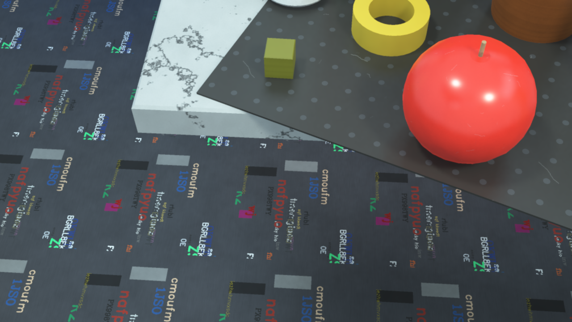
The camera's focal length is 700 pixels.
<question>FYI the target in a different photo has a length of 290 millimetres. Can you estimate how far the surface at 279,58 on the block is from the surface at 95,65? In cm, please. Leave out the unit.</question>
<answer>106.3</answer>
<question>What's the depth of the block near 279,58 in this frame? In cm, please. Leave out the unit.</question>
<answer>46.5</answer>
